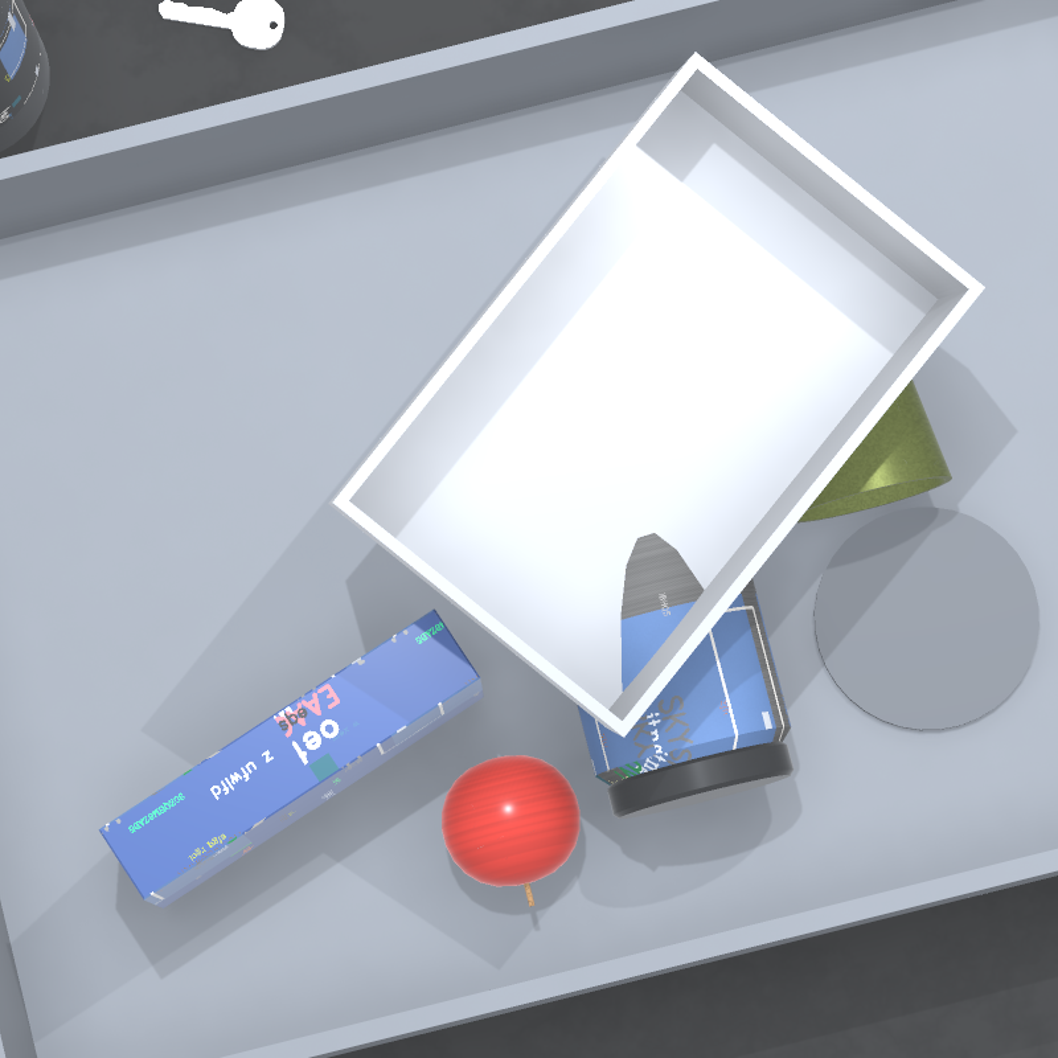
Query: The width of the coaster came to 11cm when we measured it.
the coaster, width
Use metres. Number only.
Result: 0.11
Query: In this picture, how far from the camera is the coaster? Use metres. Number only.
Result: 2.2
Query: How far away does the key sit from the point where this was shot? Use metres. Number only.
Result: 2.25
